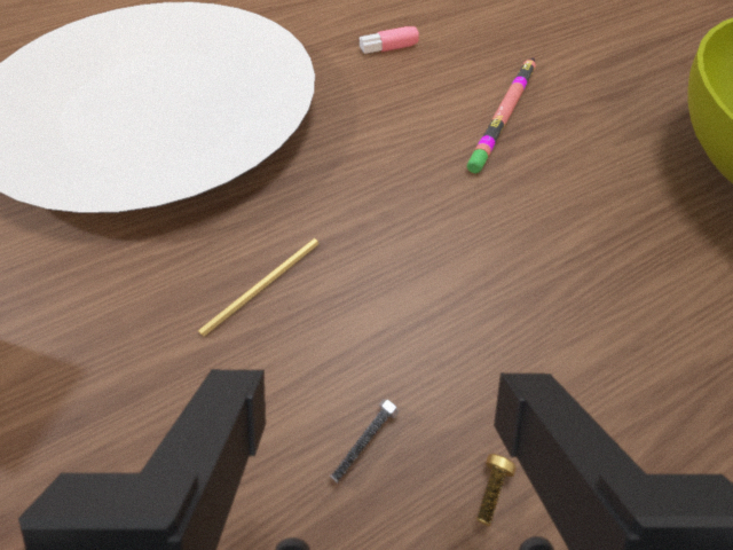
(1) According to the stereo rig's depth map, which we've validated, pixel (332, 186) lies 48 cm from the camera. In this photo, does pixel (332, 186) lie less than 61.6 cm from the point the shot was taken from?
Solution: yes
